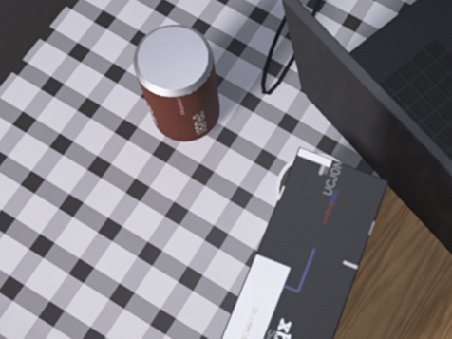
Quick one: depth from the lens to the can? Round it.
Its depth is about 60 cm.

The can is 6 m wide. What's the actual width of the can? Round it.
6 m can't be right. It looks like about 6 cm.

